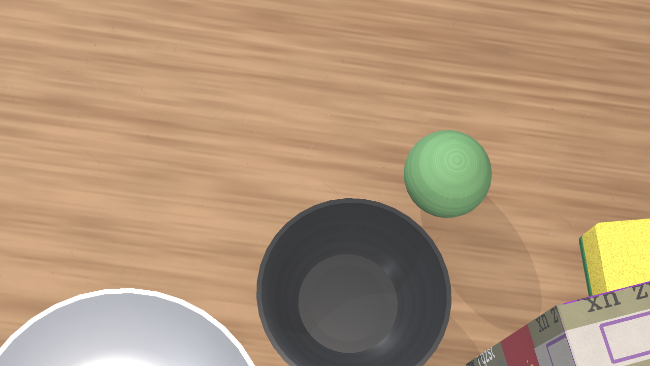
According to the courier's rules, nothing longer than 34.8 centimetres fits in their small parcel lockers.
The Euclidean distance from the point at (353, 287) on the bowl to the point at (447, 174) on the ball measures 9.6 centimetres.
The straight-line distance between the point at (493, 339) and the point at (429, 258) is 7.1 centimetres.
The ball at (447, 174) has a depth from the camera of 69.7 centimetres.
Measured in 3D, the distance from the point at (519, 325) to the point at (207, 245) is 20.9 centimetres.
